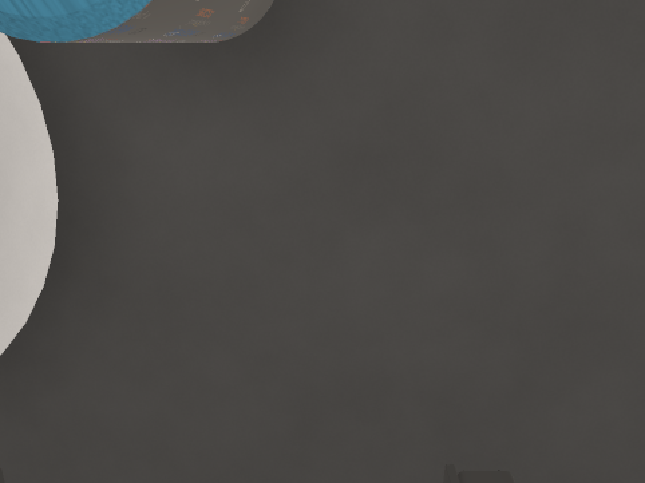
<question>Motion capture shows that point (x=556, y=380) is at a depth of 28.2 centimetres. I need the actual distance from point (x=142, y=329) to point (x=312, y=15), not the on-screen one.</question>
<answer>14.2 centimetres</answer>
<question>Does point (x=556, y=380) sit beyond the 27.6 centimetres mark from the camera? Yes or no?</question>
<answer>yes</answer>
